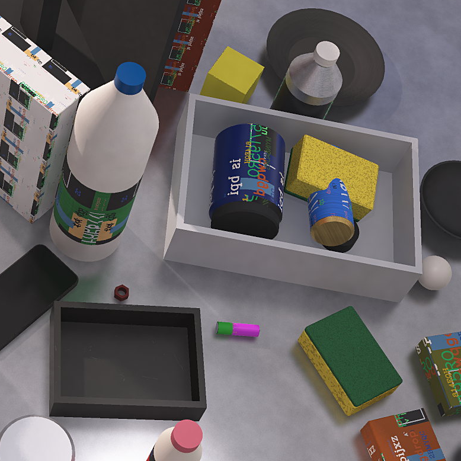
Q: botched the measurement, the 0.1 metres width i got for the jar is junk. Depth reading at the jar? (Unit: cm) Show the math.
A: Actual size ≈ 8.7 cm
Edge pixels: (211, 177), (283, 183)
Size in pixels = √((283 − 211)² + (183 − 177)²) = 72 px
Focal length ≈ 1230 px
Depth = focal length × actual size ÷ size in pixels = 1230 × 8.7 ÷ 72 = 148.6 cm
